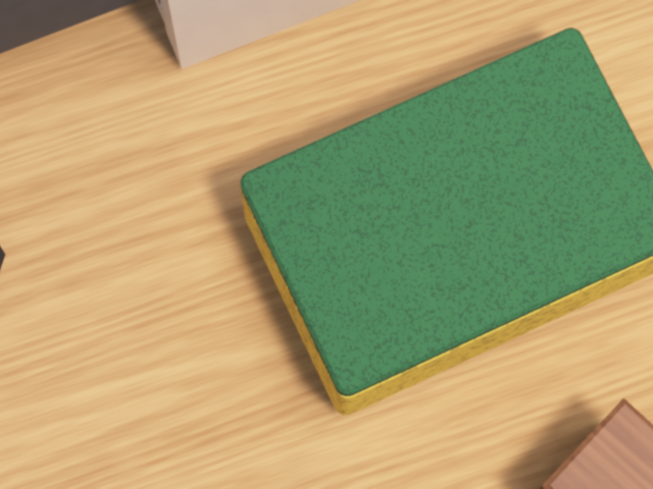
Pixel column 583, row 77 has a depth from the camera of 57 centimeters.
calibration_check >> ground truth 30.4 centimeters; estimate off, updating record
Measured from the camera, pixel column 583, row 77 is 30.4 centimeters away.
